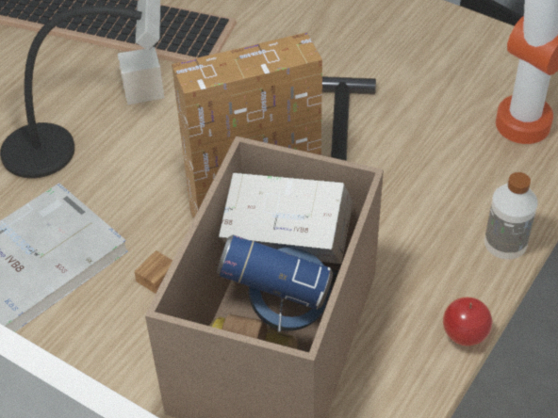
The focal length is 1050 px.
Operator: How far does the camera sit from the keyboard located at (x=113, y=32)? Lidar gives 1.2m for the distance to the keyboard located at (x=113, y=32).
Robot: 1.2m
